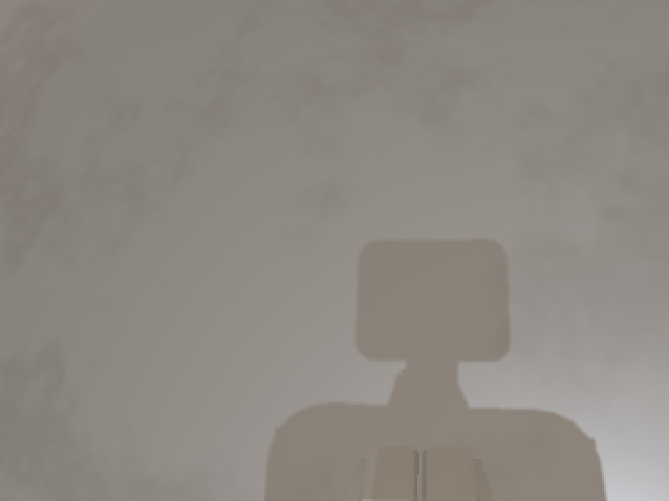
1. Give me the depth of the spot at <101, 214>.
About 242 millimetres
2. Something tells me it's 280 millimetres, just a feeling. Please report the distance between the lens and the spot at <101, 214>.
About 242 millimetres
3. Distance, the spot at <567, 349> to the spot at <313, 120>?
About 122 millimetres
